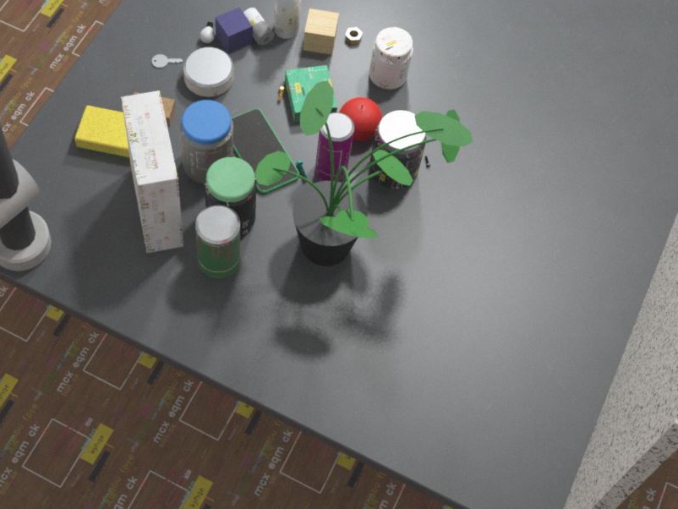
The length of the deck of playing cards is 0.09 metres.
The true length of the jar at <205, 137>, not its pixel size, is 0.12 metres.
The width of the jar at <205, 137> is 0.08 metres.
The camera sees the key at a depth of 2.01 metres.
